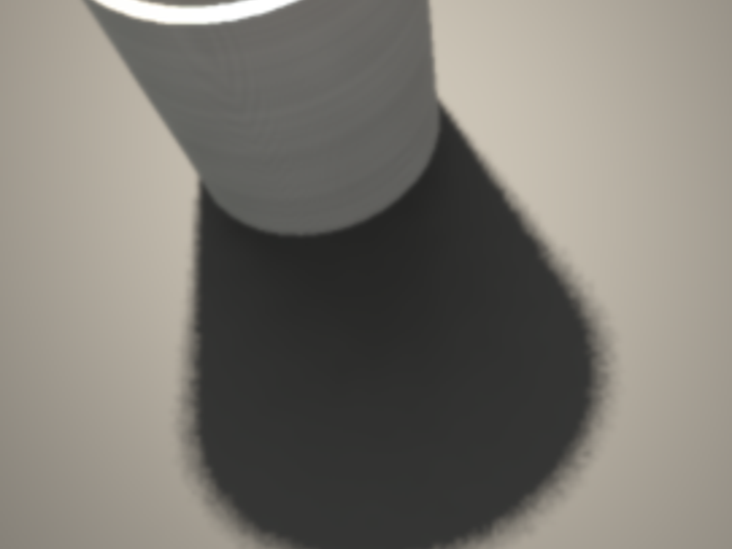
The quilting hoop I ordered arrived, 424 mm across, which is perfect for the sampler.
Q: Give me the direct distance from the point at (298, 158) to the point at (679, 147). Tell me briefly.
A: They're about 78 mm apart.
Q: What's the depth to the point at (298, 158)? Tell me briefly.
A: I'd say 657 mm.
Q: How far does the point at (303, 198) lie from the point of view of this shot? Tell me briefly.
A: The camera is 670 mm from the point at (303, 198).
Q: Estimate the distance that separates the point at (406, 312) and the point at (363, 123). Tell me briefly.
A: Roughly 39 mm.
